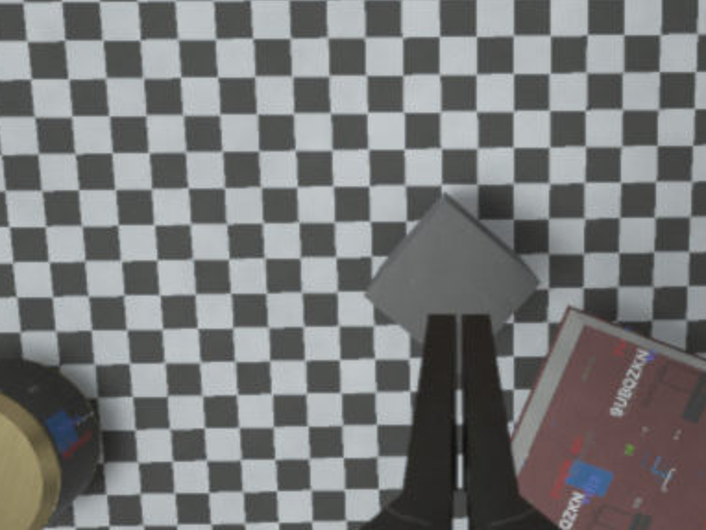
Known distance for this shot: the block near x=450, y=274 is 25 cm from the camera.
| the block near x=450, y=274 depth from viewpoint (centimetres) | 25 |
